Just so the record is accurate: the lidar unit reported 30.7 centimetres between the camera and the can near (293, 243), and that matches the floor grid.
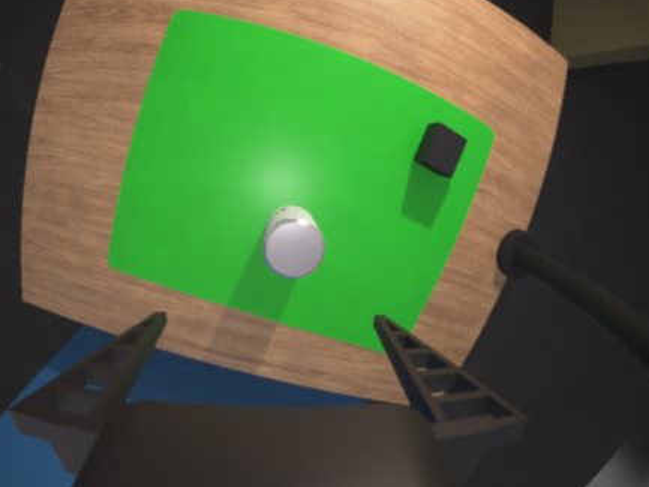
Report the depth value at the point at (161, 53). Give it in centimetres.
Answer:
31.4 centimetres from the camera.
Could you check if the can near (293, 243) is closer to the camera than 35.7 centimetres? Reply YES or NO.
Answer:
YES
